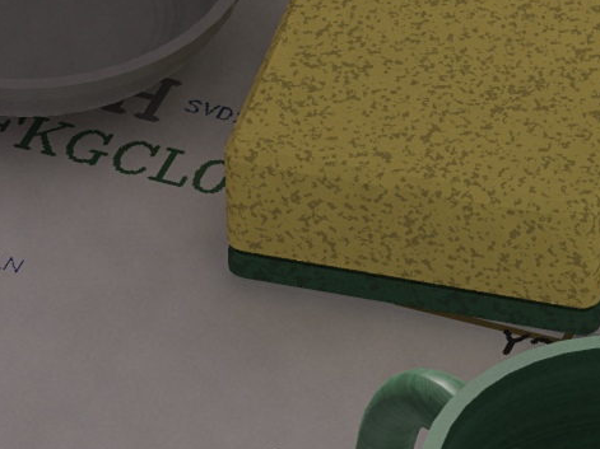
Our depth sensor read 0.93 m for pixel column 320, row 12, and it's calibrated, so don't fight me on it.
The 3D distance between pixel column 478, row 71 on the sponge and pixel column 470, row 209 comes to 0.028 m.
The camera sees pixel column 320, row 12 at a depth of 0.93 m.
